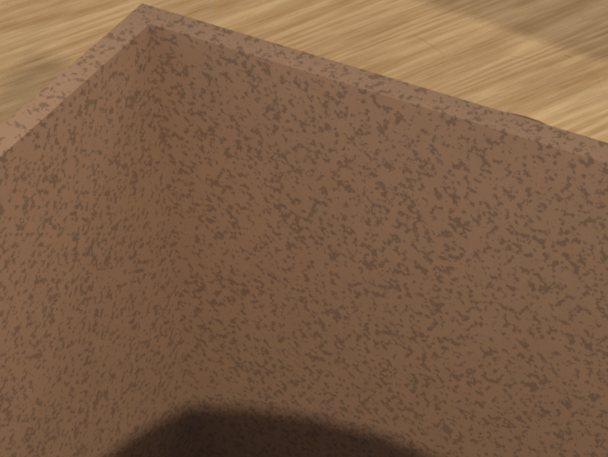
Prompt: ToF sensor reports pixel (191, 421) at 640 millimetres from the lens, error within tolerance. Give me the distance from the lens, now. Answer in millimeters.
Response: 640 millimetres.

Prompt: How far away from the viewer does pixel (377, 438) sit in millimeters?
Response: 587 millimetres.

